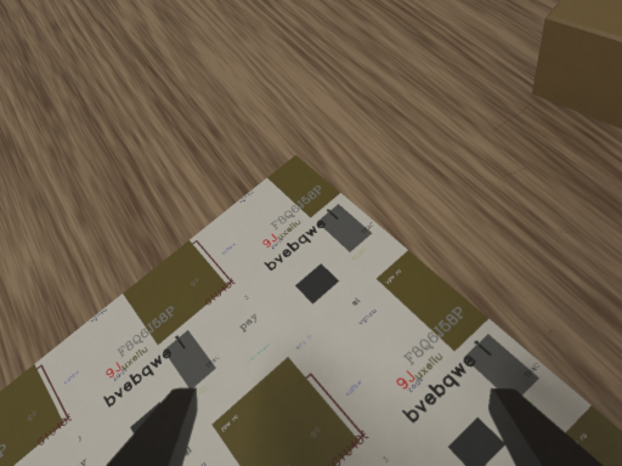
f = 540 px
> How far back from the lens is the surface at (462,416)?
6 inches
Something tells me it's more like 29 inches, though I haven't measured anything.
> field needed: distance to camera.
6 inches
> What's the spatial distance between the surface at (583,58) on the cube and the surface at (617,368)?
4 inches
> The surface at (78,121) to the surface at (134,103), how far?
1 inch
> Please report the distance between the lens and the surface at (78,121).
10 inches
